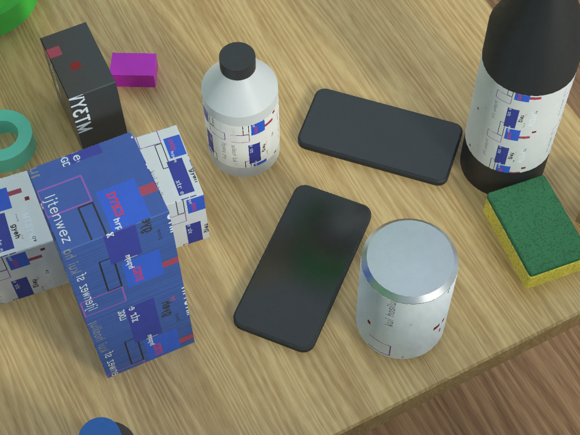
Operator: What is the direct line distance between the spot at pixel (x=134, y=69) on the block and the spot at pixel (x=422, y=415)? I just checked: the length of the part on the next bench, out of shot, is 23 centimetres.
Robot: 73.3 centimetres
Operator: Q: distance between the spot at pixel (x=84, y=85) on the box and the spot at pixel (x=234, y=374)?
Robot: 27.8 centimetres
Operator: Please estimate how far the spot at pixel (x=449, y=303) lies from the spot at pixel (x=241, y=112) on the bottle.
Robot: 23.4 centimetres
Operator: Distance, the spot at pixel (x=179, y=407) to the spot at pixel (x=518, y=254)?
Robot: 30.9 centimetres
